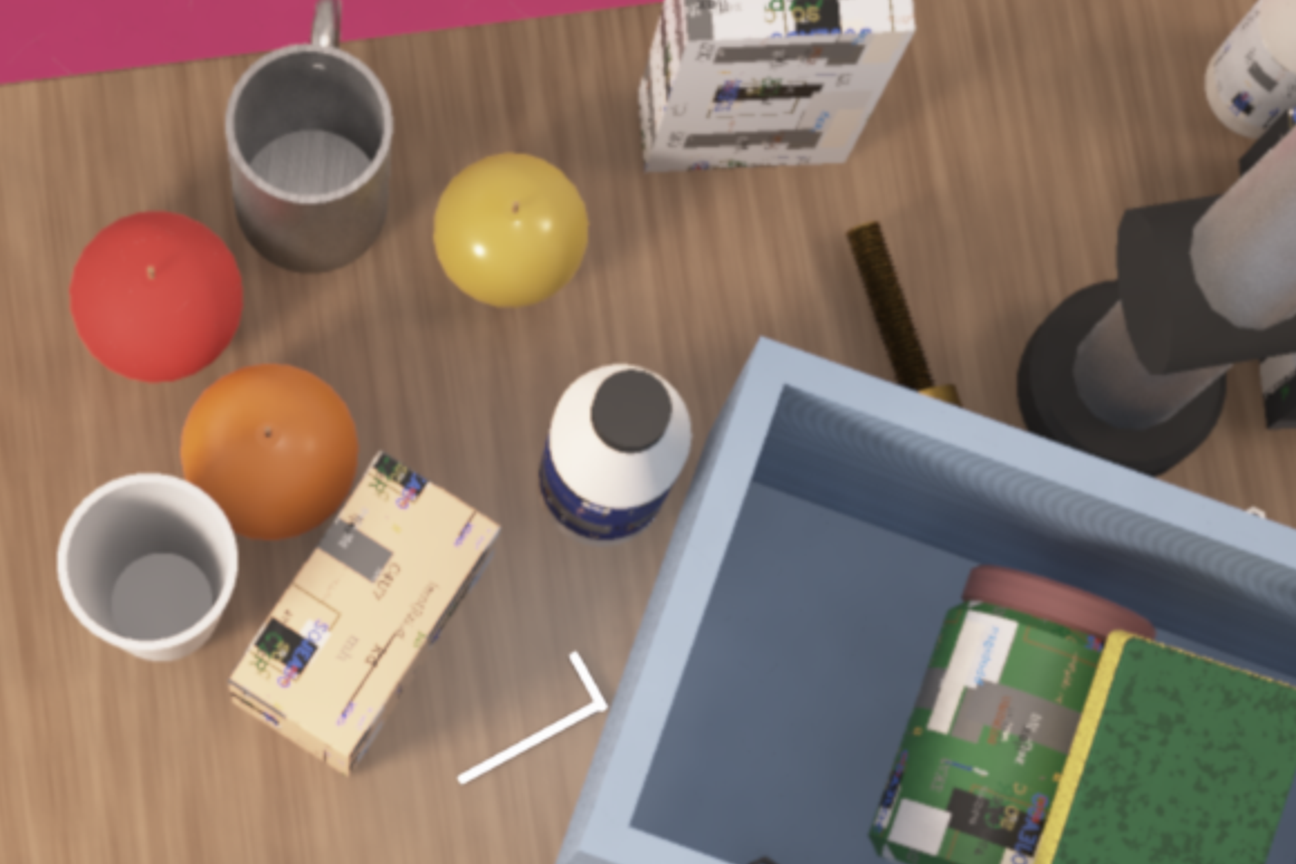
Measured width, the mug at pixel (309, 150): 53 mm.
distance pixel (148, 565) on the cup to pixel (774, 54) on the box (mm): 264
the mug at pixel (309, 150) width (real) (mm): 53
